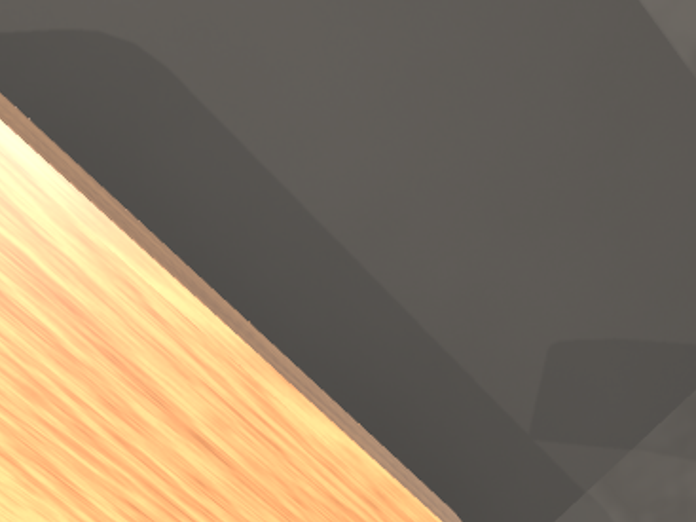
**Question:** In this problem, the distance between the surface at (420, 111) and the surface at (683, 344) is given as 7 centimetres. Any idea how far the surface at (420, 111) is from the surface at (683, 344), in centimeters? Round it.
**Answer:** 7

